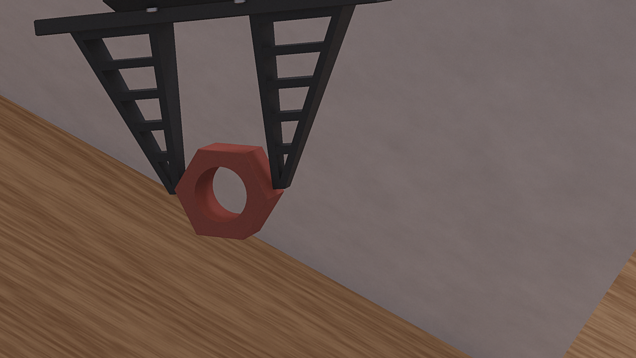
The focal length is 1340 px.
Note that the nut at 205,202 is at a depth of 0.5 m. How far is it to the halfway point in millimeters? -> 250
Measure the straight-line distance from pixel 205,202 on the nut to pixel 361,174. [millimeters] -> 853
